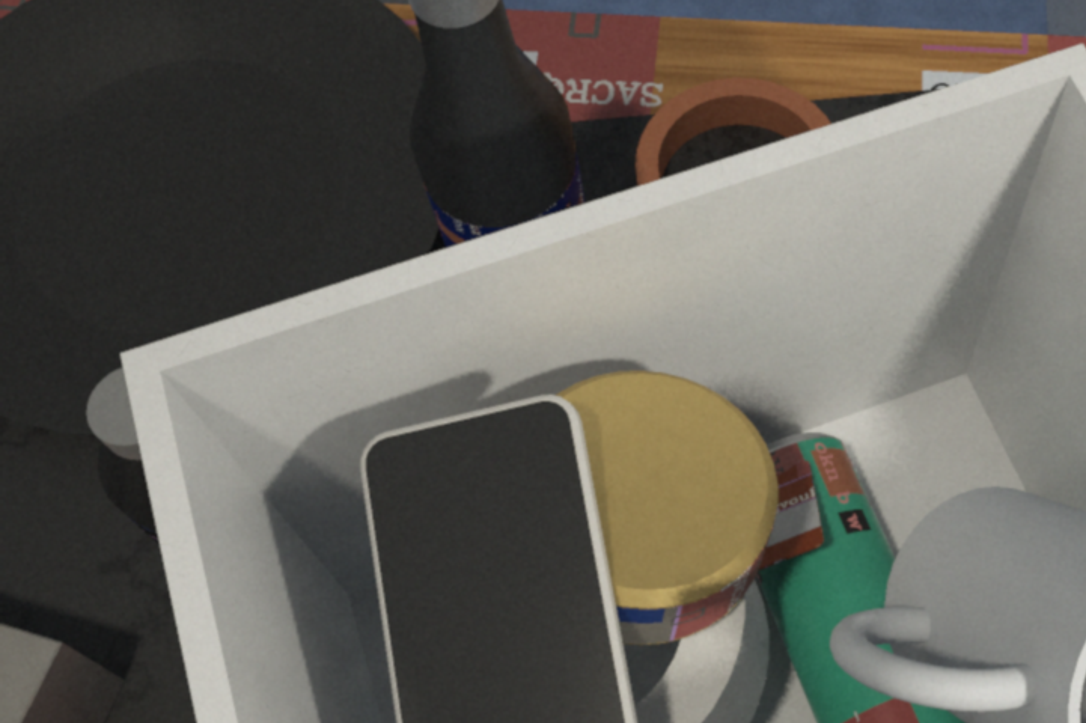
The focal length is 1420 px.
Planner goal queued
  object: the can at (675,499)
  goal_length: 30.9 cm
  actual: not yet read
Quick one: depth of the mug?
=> 34.6 cm.
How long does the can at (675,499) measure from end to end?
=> It comes to about 8.3 cm.
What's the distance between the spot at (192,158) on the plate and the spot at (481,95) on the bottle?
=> 26.2 cm
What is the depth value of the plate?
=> Roughly 68.4 cm from the viewpoint.
